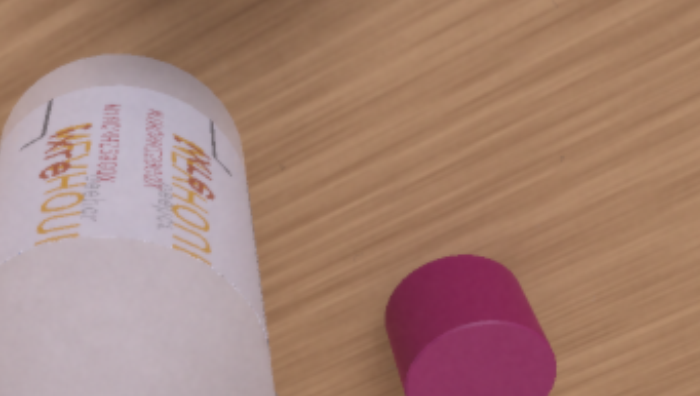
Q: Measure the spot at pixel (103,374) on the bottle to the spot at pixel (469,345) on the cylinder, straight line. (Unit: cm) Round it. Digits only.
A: 11
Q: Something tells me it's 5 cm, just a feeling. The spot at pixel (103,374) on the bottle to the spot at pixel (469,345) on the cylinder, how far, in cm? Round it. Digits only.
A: 11
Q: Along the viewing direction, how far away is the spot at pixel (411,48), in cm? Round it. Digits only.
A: 21
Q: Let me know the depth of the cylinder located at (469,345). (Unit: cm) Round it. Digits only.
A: 22
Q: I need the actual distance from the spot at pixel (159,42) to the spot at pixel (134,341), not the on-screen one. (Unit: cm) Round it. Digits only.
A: 9
